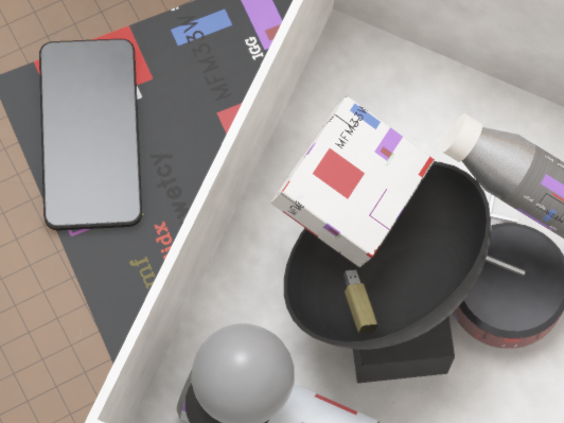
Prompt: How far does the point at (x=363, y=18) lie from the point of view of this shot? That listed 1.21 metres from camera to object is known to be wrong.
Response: 1.6 metres

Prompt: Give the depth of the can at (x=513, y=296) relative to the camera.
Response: 1.51 metres

